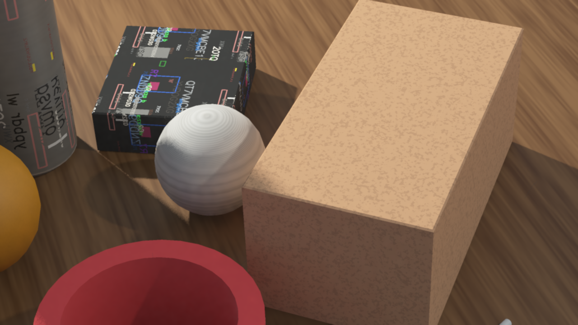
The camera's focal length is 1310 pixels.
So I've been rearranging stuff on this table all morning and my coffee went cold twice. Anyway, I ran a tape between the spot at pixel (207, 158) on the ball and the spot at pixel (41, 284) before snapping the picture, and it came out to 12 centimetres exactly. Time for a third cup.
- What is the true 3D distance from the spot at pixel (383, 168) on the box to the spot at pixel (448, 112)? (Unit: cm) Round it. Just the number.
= 6
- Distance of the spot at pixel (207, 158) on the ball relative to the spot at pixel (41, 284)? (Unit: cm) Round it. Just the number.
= 12
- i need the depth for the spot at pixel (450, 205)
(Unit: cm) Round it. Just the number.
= 68
